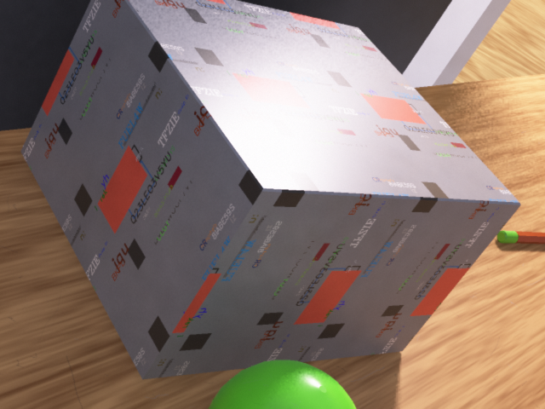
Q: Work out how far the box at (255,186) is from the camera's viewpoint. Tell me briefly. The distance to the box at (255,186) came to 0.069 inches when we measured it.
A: Roughly 13.1 inches. The 0.069 inches figure must have the wrong number or unit.
